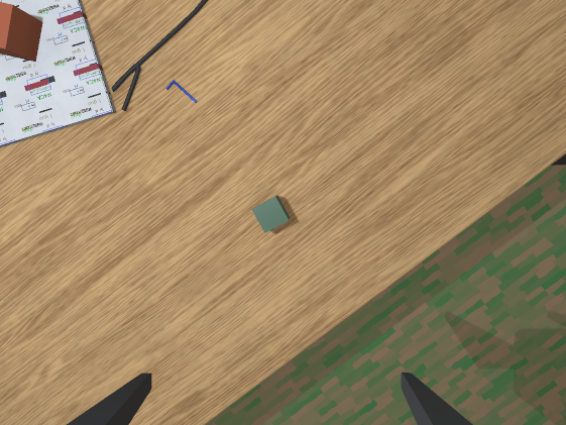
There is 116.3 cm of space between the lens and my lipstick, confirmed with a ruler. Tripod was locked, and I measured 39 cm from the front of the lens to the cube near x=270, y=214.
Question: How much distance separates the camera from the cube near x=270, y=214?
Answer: 39 cm.

